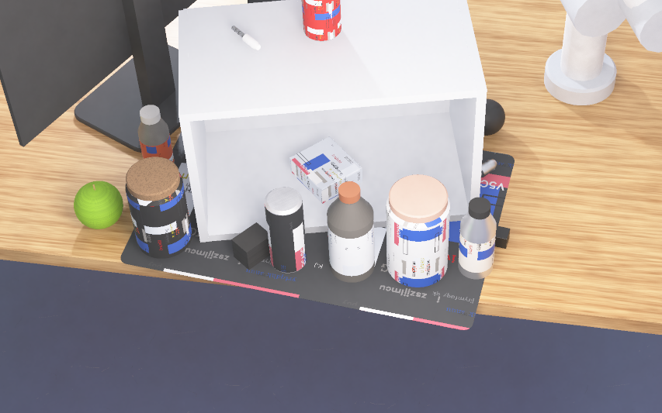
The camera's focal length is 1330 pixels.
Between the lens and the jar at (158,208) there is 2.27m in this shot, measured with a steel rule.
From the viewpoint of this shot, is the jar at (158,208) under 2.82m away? Yes
